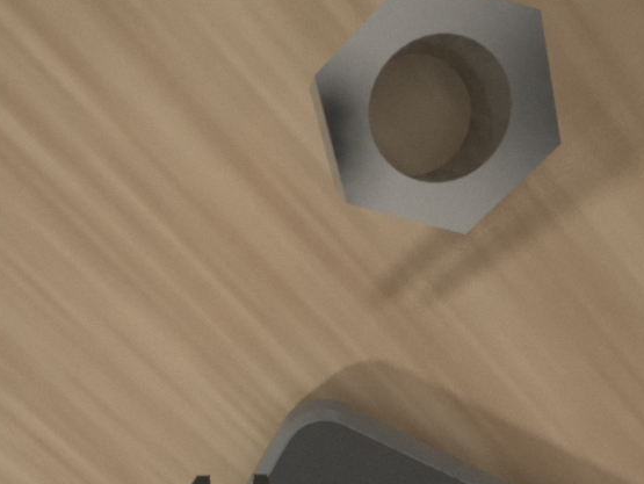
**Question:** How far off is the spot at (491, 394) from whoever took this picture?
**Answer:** About 12.5 centimetres

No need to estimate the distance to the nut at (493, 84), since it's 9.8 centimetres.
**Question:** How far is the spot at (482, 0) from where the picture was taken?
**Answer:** About 8.9 centimetres

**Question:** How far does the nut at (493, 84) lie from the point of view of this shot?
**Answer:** 9.8 centimetres

